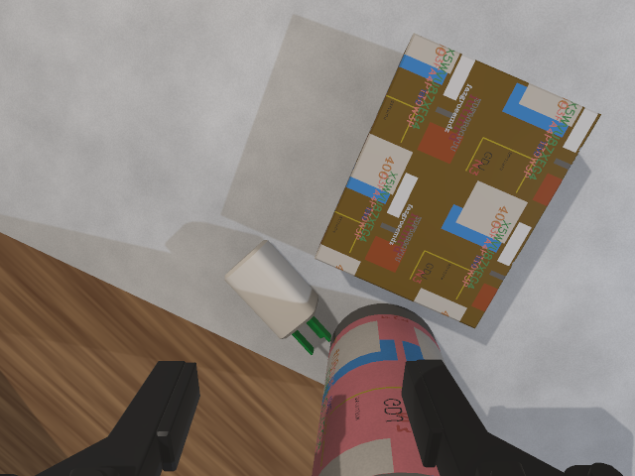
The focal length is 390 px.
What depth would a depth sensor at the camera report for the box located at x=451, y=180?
It's roughly 16.7 cm from the lens.
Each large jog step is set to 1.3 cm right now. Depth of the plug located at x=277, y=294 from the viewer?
19.6 cm from the camera.
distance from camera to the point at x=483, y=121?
Close to 16 cm.
